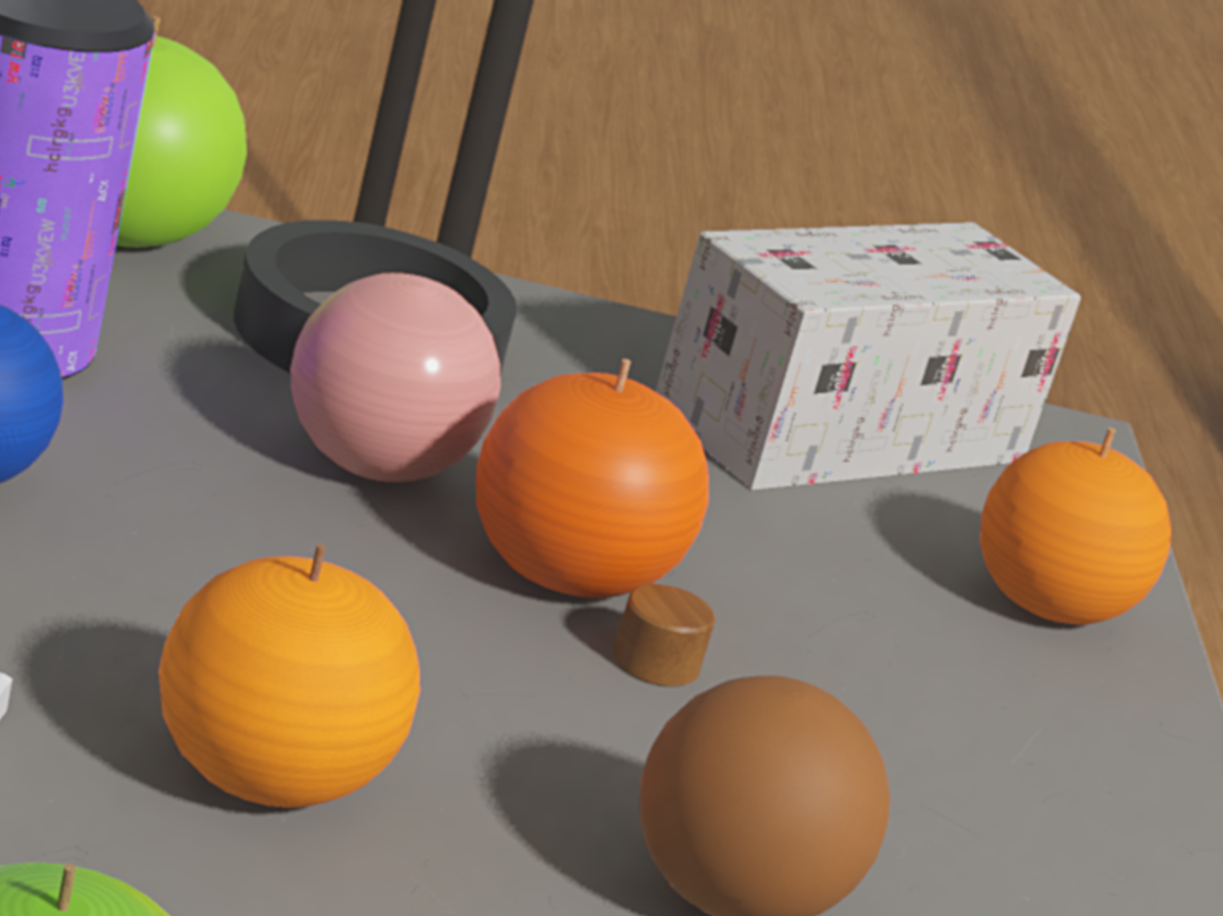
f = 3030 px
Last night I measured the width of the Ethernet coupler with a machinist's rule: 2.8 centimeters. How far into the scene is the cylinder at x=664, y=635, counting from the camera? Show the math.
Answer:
True size ≈ 2.6 cm
Edges: (622, 622), (705, 648)
Size in pixels = √((705 − 622)² + (648 − 622)²) = 87 px
Depth = focal length × true size / size in pixels = 3030 × 2.6 / 87 = 90.6 cm
